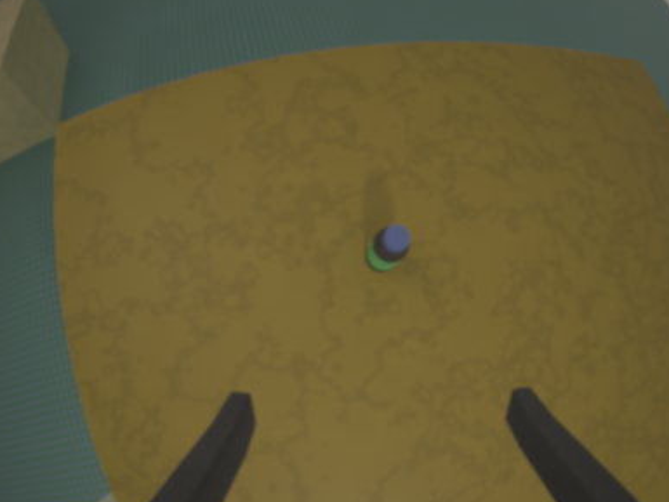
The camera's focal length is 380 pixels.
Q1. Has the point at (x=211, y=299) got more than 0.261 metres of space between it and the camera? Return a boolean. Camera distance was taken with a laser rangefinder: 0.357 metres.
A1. true

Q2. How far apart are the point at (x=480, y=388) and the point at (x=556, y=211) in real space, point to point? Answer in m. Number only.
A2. 0.248

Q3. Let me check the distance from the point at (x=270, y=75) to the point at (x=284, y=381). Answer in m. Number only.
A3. 0.353

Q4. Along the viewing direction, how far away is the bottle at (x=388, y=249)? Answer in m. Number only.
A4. 0.325

